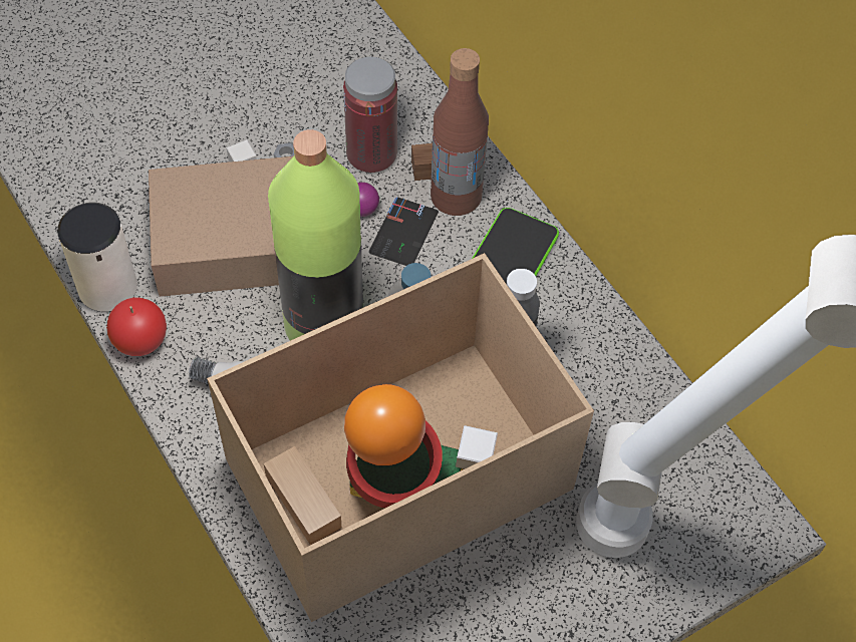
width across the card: 0.05 meters
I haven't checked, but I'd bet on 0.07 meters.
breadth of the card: 0.05 meters
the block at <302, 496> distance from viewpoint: 1.39 meters
